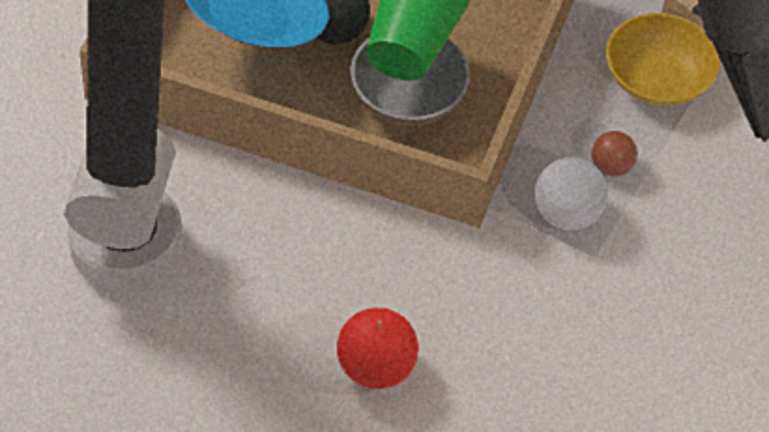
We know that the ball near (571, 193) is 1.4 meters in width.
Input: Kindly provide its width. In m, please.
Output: 1.4 meters can't be right. It looks like about 0.06 meters.
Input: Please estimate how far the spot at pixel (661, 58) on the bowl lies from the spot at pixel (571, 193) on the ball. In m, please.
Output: 0.24 meters
